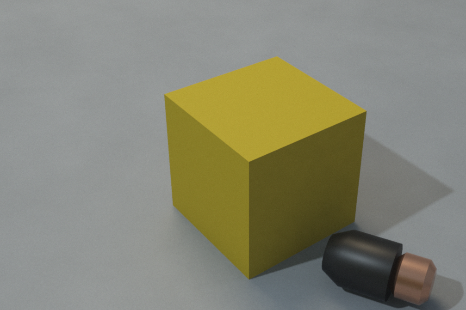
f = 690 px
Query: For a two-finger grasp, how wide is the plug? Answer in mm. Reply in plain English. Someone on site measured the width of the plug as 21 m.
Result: 21 m can't be right. It looks like about 21mm.
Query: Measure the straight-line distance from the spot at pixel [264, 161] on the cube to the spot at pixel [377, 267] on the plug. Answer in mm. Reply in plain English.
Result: Just about 54mm.
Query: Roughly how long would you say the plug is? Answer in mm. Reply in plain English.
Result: Somewhere around 39mm.
